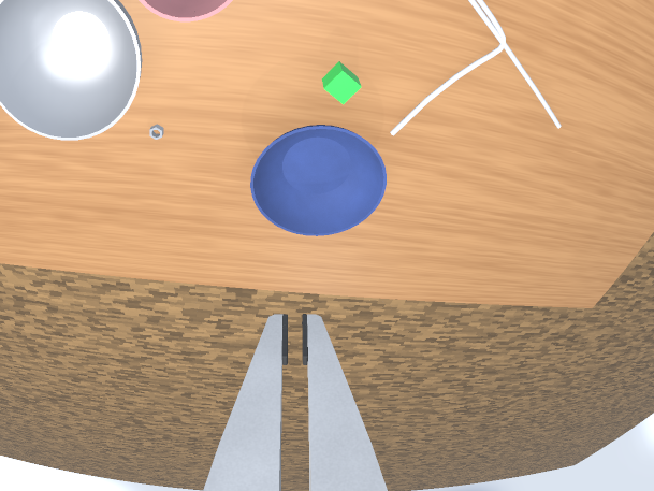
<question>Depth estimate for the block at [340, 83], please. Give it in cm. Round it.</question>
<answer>36 cm.</answer>
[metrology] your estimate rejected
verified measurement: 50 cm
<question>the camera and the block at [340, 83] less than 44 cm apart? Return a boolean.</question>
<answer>False</answer>
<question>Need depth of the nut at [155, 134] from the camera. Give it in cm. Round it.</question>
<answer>55 cm.</answer>
